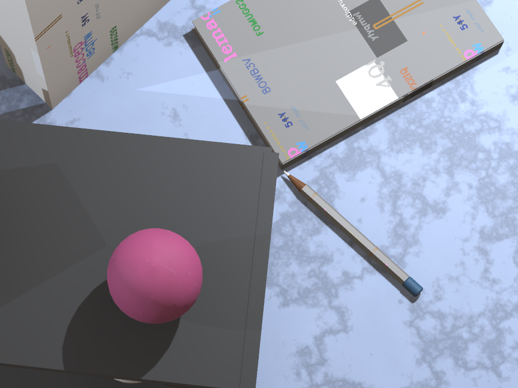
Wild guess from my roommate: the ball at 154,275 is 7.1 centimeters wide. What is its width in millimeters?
60
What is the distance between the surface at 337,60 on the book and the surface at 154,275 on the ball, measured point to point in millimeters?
331
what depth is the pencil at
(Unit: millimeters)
1097
